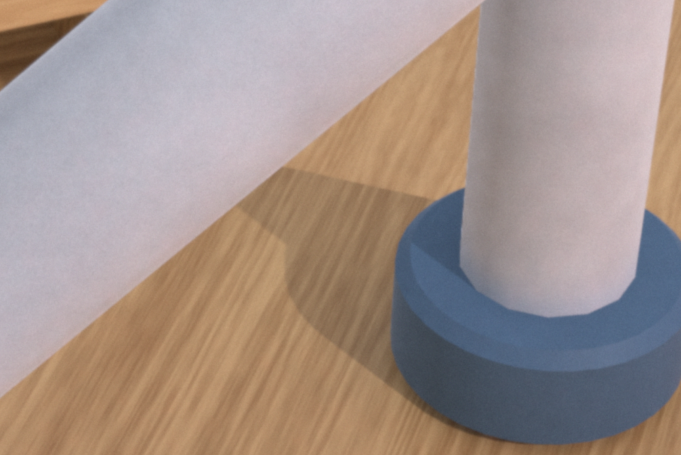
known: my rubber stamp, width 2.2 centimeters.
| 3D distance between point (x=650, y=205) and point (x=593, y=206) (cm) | 146.2 |
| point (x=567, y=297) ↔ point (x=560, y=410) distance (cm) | 3.1 |
